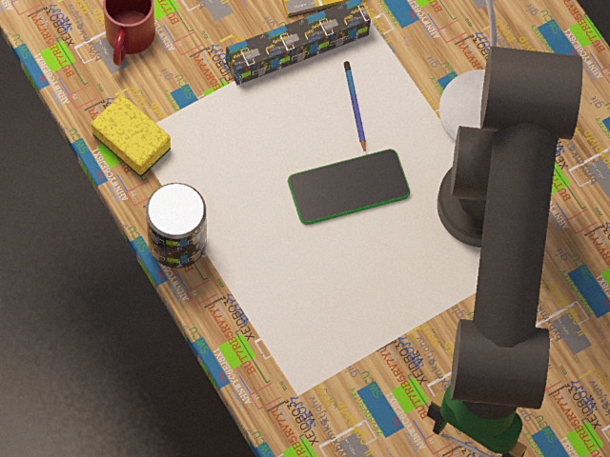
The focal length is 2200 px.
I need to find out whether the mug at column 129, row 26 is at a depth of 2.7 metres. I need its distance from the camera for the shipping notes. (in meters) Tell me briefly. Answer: Measured from the camera, the mug at column 129, row 26 is 2.8 metres away.
